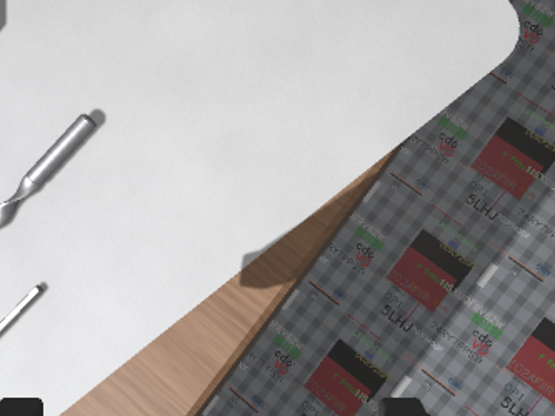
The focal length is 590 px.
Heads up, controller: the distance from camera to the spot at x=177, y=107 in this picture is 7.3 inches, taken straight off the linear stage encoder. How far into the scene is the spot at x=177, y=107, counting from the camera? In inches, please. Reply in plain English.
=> The depth is 7.3 inches.
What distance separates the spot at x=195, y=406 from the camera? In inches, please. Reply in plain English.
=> That's 7.1 inches.
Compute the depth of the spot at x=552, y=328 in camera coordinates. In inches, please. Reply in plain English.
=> The camera is 31.1 inches from the spot at x=552, y=328.
